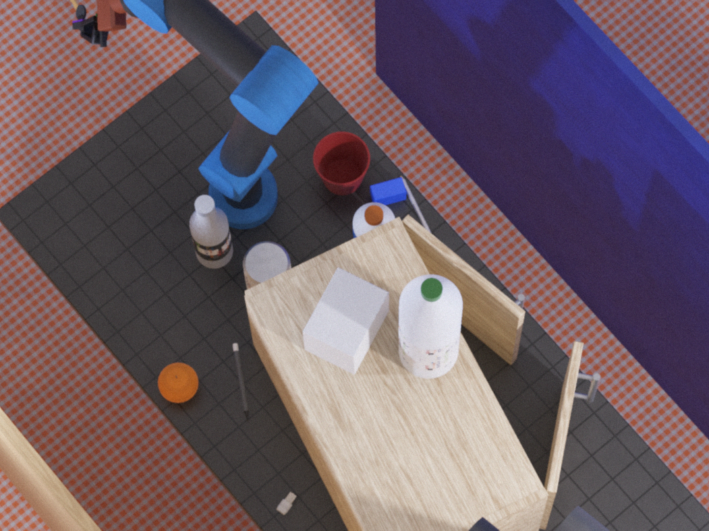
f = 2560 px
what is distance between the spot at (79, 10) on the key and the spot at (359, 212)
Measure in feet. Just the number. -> 1.8
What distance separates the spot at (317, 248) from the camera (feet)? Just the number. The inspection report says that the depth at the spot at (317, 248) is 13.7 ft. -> 13.7
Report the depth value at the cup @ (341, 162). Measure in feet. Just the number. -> 13.8
